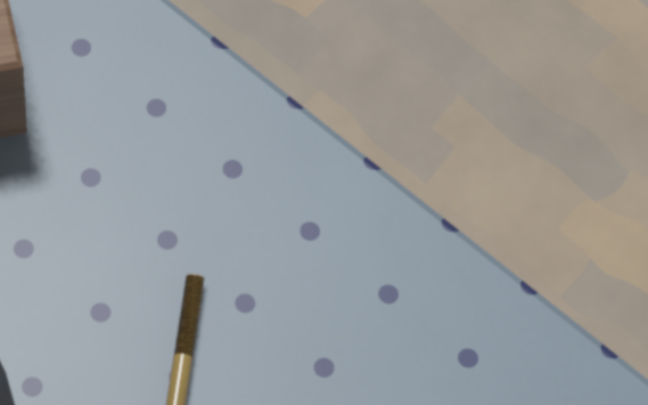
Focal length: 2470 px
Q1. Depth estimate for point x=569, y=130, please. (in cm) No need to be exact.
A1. 140 cm

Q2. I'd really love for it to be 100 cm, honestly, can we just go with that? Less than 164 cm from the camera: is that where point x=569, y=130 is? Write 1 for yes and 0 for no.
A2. 1

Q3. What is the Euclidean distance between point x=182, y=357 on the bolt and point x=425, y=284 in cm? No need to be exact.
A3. 5 cm

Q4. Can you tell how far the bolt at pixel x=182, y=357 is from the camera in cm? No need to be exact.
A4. 48 cm

